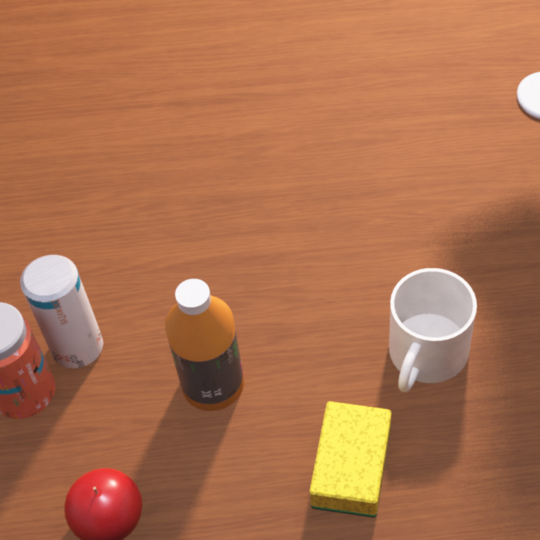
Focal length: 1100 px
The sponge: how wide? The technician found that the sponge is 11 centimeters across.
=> For the sponge, the width is 11 centimeters.
